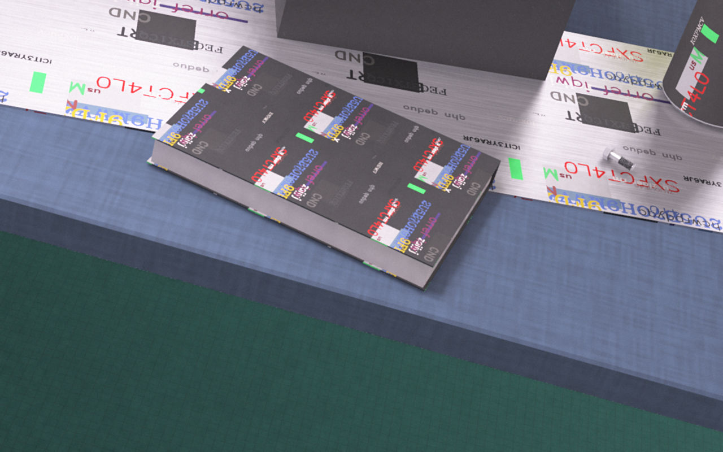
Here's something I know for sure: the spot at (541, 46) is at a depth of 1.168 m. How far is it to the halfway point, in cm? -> 58.4 cm.
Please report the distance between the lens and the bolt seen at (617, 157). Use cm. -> 112.3 cm.
